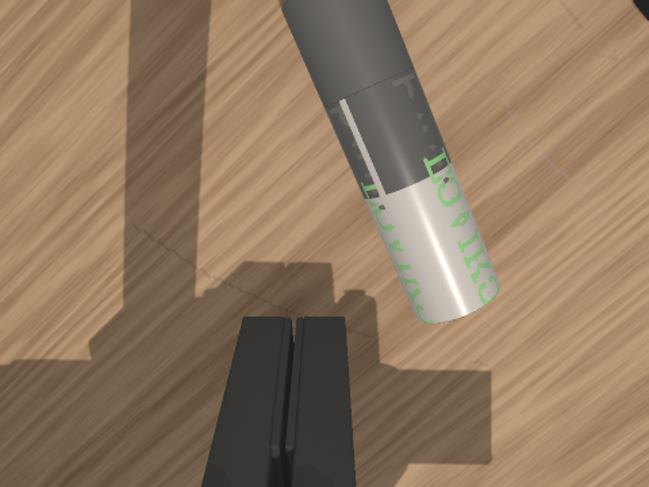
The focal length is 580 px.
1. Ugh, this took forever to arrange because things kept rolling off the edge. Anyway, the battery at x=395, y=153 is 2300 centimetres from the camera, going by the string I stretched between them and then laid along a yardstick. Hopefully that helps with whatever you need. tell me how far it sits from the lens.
Roughly 10.2 centimetres. The 2300 centimetres figure must have the wrong number or unit.
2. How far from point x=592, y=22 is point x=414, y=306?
6.6 centimetres
